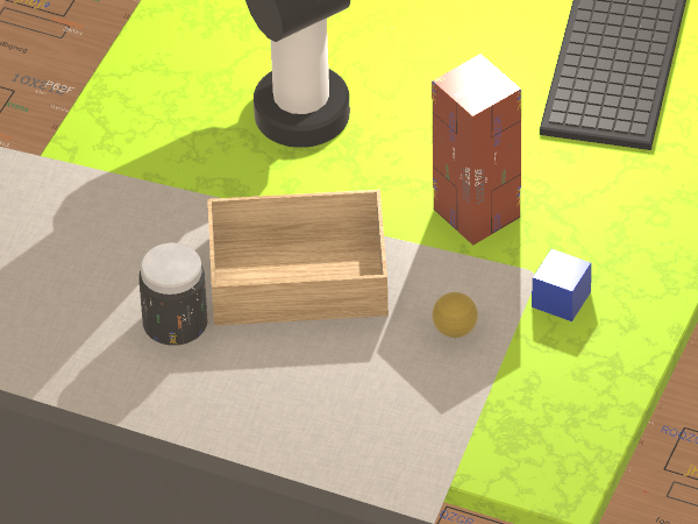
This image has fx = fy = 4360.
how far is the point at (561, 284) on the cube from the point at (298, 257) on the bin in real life About 0.31 m apart.
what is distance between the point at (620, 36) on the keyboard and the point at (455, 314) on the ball Around 0.5 m, point to point.
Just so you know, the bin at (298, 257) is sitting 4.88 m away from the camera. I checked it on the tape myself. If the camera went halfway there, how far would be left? It works out to 2.44 m.
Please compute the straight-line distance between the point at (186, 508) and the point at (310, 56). 0.86 m
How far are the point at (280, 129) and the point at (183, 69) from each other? I get 0.18 m.
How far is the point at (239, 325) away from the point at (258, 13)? Straight line: 0.36 m.
